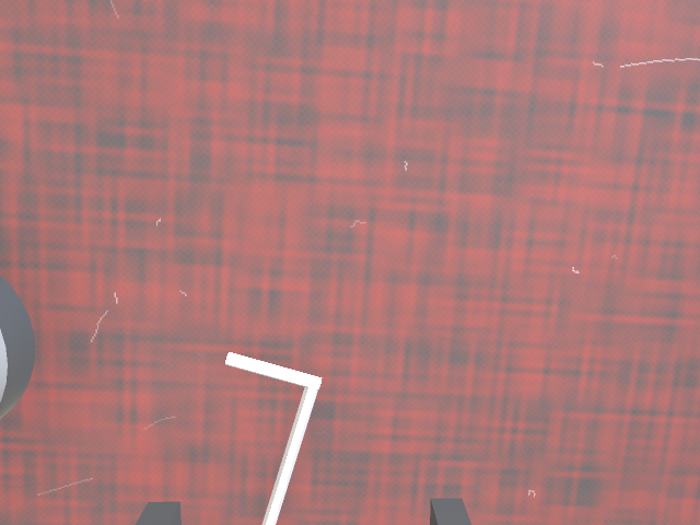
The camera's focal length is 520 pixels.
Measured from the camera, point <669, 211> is 17 centimetres away.
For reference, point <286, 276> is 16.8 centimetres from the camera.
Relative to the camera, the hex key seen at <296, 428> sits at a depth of 17.1 centimetres.
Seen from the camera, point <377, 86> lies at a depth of 16.1 centimetres.
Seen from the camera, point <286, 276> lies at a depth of 16.8 centimetres.
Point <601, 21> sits 16.1 centimetres from the camera.
